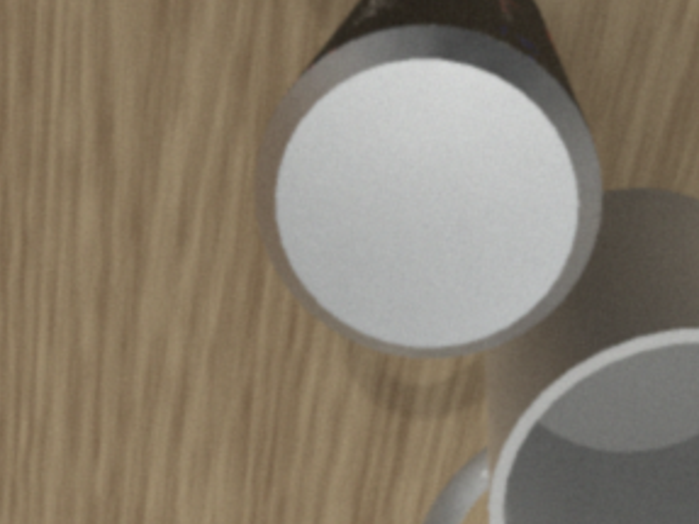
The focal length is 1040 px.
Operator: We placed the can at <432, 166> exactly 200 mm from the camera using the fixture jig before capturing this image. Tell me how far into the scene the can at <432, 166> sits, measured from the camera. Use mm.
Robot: The answer is 200 mm.
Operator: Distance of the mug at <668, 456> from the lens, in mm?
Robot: 400 mm.
